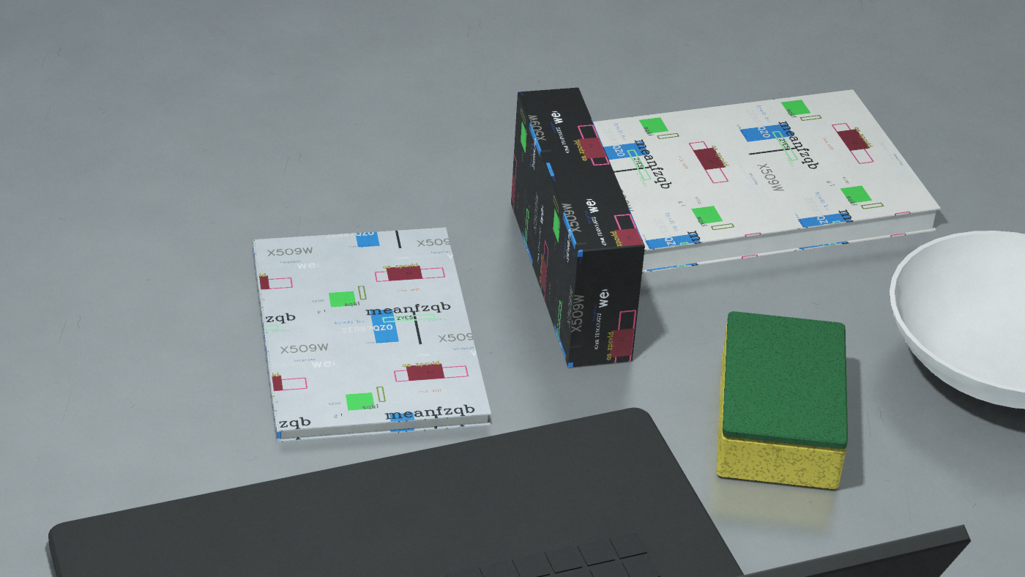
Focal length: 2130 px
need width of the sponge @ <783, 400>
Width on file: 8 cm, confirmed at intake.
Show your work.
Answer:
True size = 8.0 cm, as given
Answer: 8.0 cm
